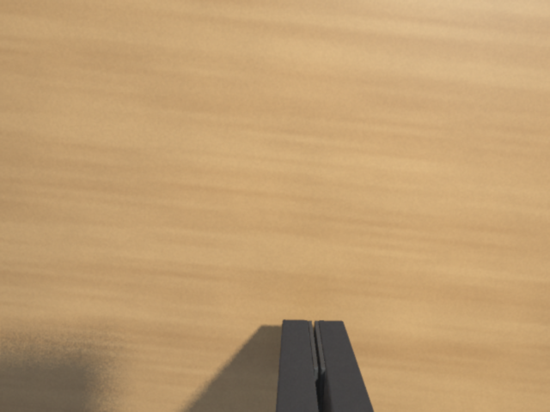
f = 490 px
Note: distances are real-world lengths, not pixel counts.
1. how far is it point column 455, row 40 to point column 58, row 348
13cm
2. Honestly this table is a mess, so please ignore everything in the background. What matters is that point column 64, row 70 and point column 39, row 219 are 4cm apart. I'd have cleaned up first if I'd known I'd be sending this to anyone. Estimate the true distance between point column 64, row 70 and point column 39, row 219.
4cm
